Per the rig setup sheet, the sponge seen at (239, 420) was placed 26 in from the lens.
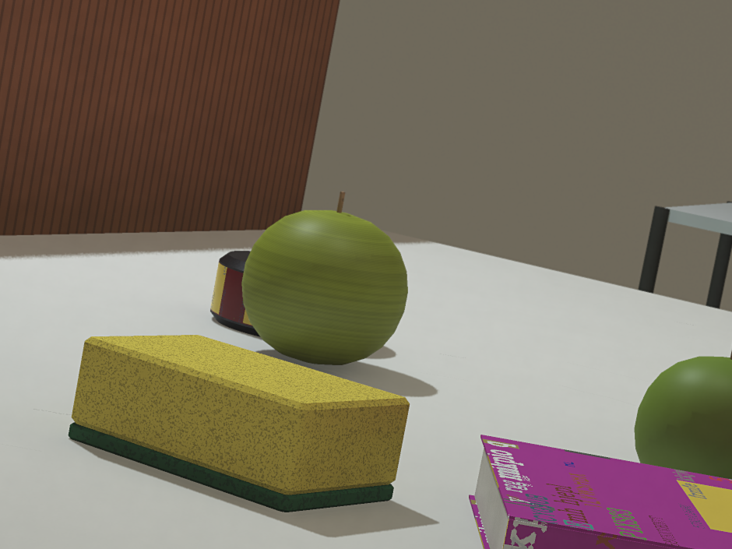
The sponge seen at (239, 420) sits 26 in from the camera.
